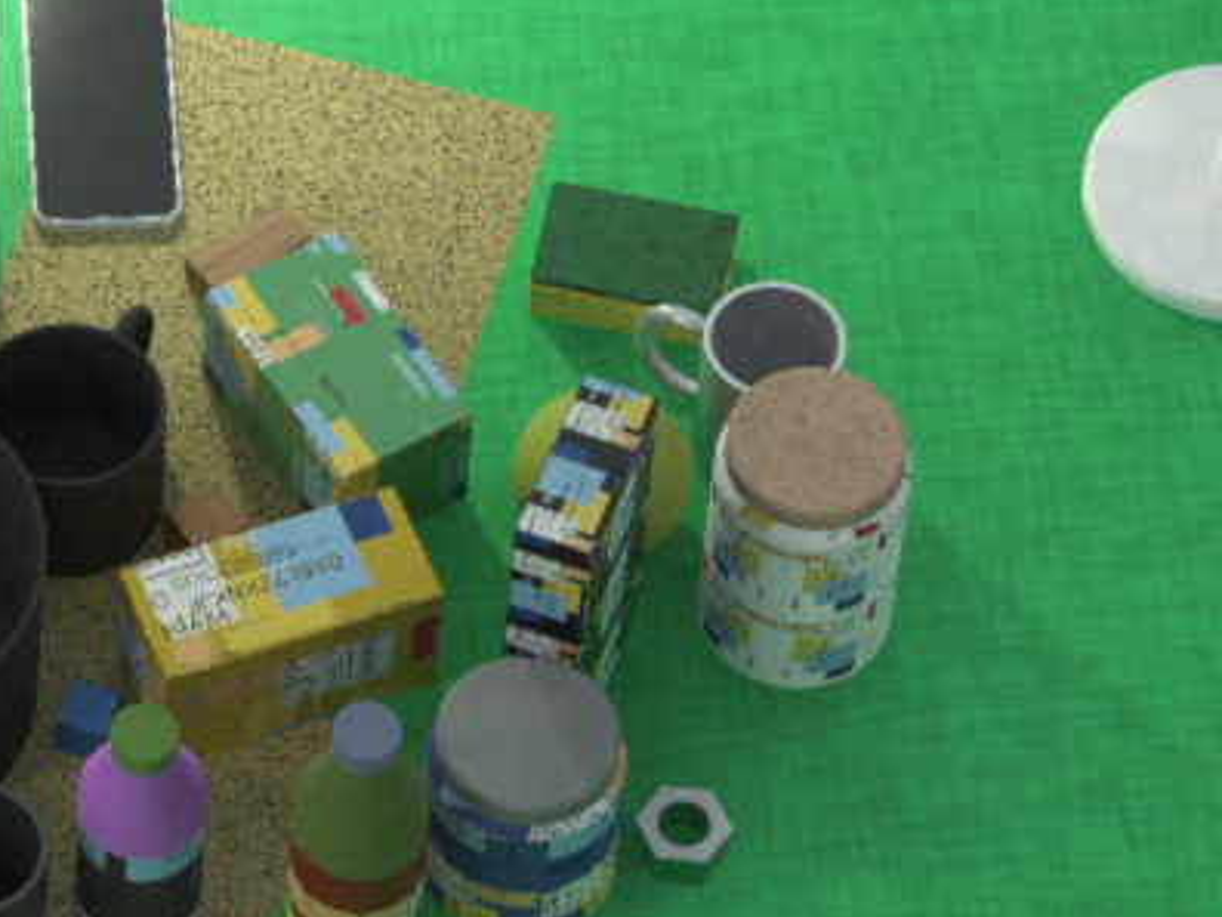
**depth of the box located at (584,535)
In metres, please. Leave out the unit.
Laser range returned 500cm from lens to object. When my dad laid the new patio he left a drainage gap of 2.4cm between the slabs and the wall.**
5

